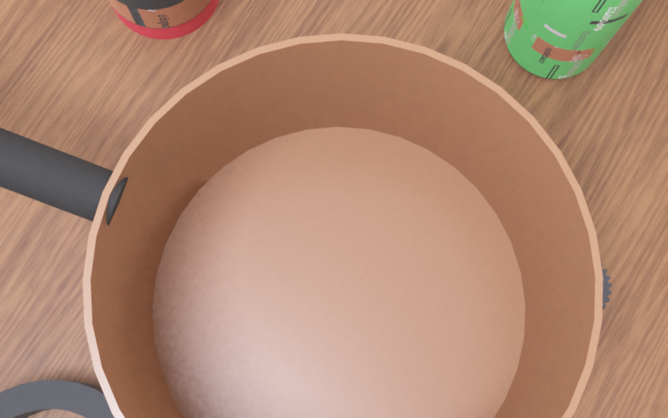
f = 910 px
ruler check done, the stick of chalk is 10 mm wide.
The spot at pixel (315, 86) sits 416 mm from the camera.
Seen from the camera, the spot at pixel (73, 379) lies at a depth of 452 mm.
